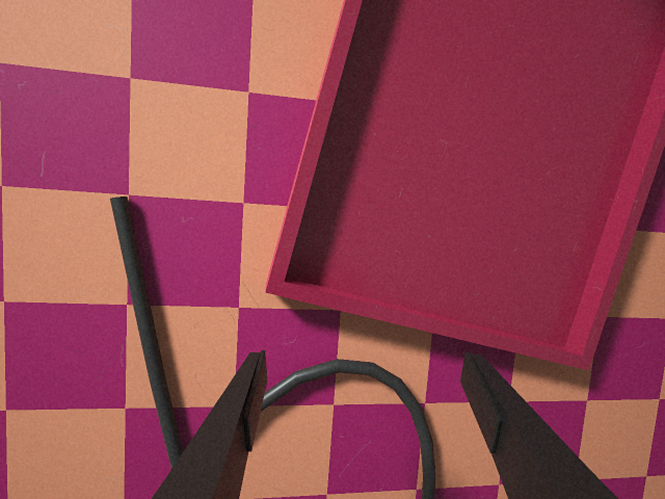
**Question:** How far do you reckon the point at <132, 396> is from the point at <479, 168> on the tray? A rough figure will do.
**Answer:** roughly 8 in

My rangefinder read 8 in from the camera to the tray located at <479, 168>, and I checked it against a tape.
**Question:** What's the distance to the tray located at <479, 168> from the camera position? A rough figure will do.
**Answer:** 8 in

